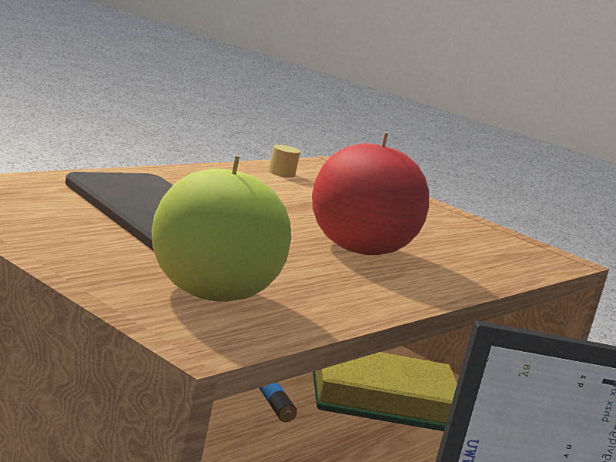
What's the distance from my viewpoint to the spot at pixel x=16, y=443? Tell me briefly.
About 22.6 in.

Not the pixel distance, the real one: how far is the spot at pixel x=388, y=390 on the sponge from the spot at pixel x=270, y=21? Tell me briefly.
roughly 157.6 in

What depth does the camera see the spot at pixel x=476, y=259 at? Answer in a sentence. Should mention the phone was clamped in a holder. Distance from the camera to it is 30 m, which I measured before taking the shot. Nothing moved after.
Roughly 29.9 in. The 30 m figure must have the wrong number or unit.

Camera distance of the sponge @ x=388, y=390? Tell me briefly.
Roughly 30.3 in.

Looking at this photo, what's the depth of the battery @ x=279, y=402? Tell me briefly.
The battery @ x=279, y=402 sits about 29.3 in away.

